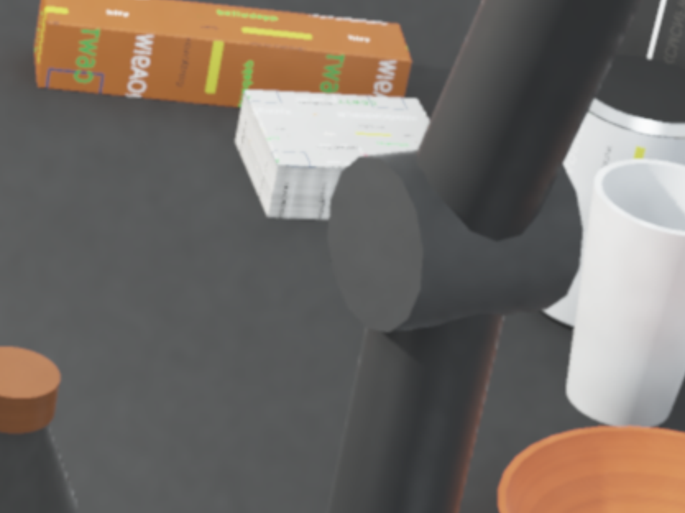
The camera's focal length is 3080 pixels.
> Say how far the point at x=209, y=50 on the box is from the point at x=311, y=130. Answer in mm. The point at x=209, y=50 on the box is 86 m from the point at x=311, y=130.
About 86 mm, going by the photo. Is 86 m a typo?
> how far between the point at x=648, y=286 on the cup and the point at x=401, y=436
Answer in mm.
Approximately 245 mm.
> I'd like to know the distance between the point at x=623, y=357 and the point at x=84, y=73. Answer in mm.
Approximately 343 mm.
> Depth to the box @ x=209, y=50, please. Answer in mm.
Approximately 1506 mm.
